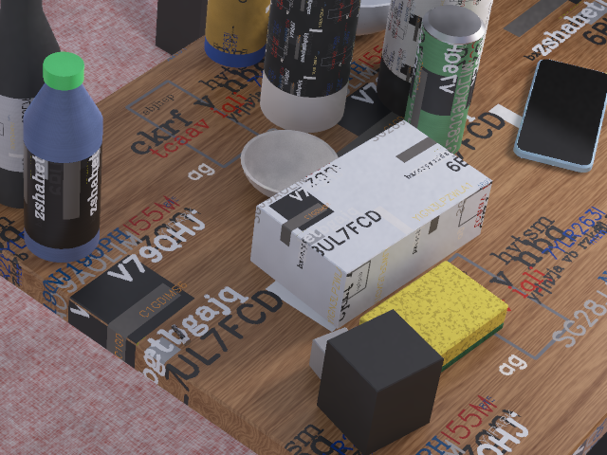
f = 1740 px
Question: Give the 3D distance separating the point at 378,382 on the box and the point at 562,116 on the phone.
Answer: 0.45 m

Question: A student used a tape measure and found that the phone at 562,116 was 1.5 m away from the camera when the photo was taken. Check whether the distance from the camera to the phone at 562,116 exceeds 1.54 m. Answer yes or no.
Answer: no

